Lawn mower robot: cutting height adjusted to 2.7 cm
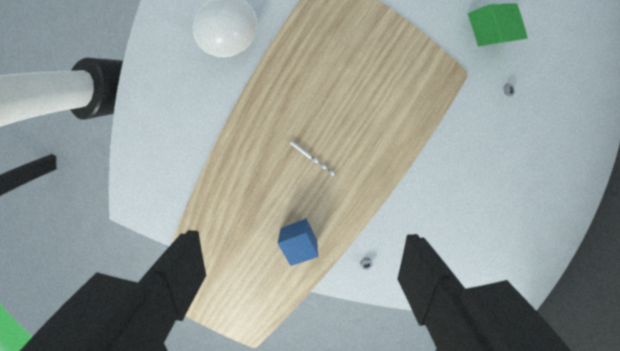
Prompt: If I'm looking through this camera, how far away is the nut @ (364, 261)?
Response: 33.9 cm.

